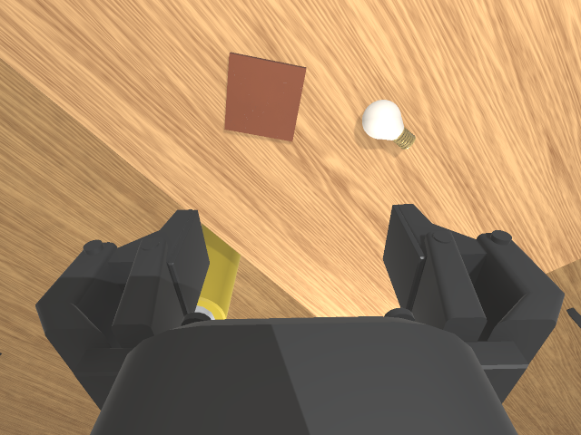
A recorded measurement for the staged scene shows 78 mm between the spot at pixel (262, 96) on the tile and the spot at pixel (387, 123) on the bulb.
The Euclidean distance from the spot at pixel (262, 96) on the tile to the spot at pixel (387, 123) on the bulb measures 78 mm.
